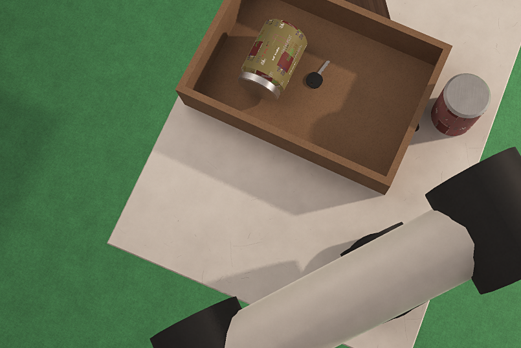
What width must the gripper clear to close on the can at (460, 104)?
Around 6.9 centimetres across.
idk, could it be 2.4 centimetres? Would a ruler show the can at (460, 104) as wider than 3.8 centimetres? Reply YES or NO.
YES
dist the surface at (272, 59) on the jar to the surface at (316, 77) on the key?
10.4 centimetres
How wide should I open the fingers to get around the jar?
Maybe 7.9 centimetres.
